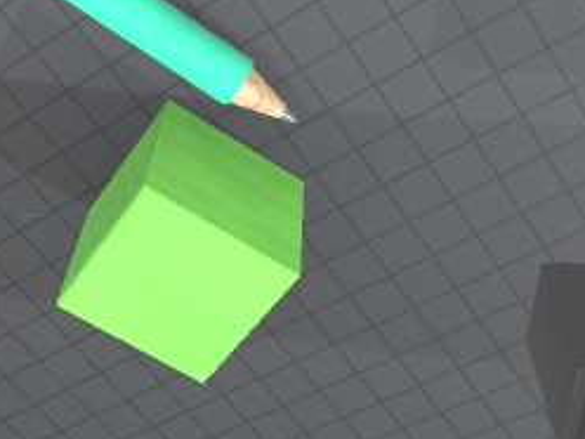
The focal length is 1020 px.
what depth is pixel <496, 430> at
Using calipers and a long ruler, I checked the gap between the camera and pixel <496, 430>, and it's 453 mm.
453 mm
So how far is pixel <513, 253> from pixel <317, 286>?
~78 mm
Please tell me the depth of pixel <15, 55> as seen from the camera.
~357 mm
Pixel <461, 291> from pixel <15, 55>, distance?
~195 mm
